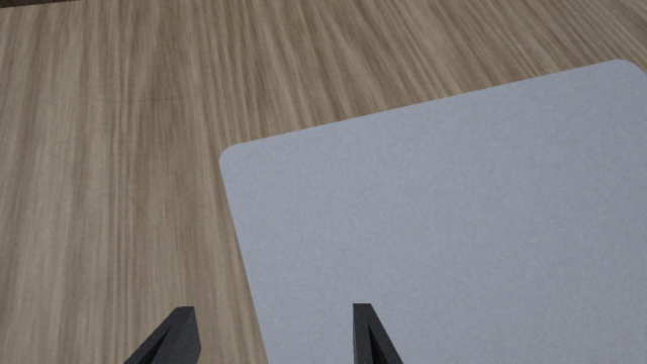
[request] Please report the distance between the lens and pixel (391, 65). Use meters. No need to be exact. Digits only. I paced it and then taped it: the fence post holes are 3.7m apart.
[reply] 0.34
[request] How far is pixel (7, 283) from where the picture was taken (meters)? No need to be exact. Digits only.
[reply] 0.23
